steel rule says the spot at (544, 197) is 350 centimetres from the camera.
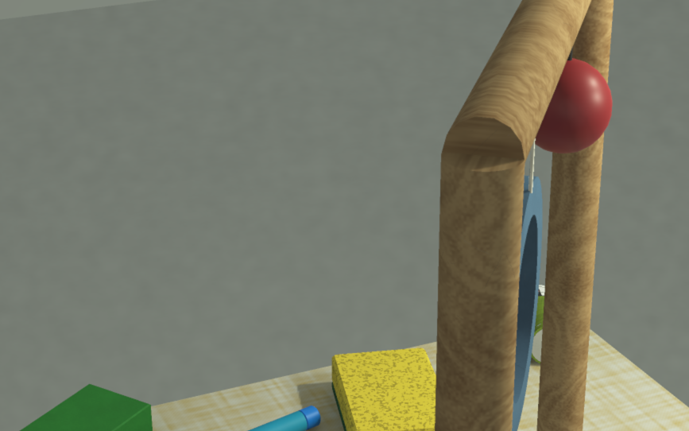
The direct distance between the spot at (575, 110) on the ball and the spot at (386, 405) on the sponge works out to 33 centimetres.
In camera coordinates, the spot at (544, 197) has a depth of 350 centimetres.
